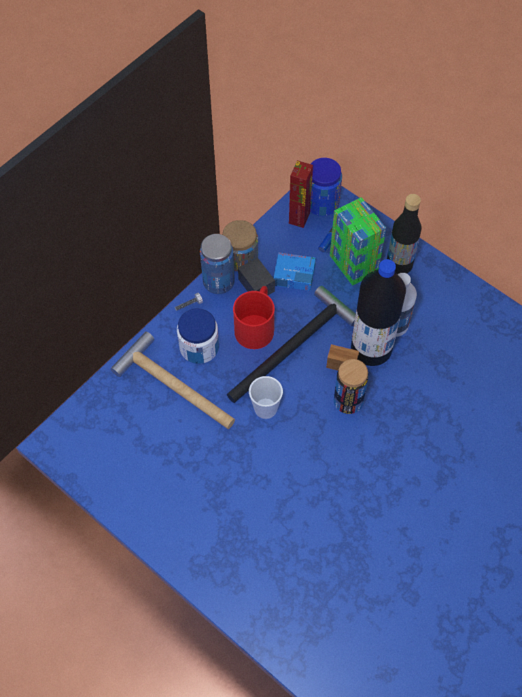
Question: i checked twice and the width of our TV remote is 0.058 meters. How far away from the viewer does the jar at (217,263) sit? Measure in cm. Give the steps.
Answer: True span ≈ 6.7 cm
Endpoints: (201, 265), (233, 262)
Span in the image = √((233 - 201)² + (265 - 262)²) = 32 px
Focal length ≈ 990 px
Distance from the camera = focal length · true span / span in the image = 990 · 6.7 / 32 = 207.3 cm
